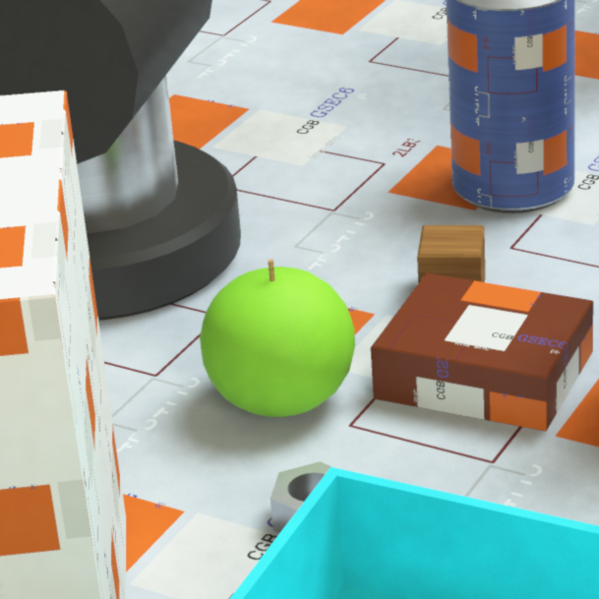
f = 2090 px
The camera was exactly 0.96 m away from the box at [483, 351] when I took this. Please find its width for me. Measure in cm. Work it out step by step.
Distance from the camera ≈ 96.0 cm (from the question)
Edge pixels: (383, 331), (582, 368)
Apparent size = sqrt((582 - 383)^2 + (368 - 331)^2) = 202 px
Physical size = distance from the camera * apparent size / focal length = 96.0 * 202 / 2090 = 9.3 cm
